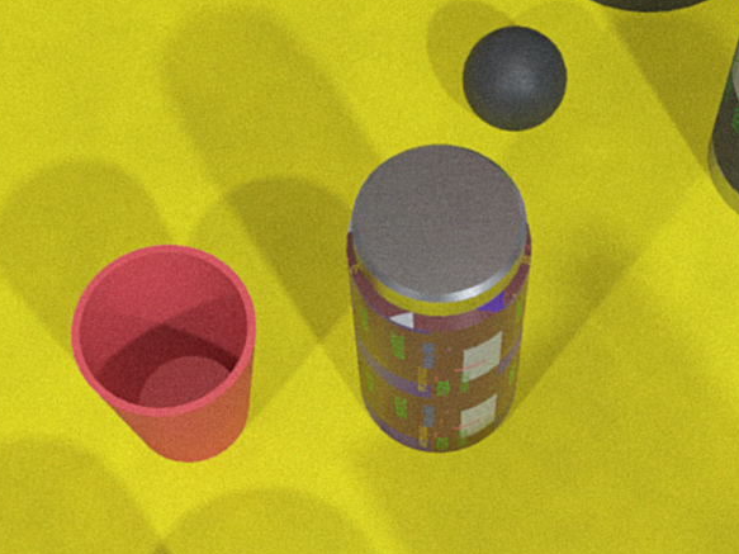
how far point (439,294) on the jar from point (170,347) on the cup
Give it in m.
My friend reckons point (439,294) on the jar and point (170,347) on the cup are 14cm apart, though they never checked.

That's roughly 0.175 m.

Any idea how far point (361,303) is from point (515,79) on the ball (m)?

Roughly 0.163 m in a straight line.

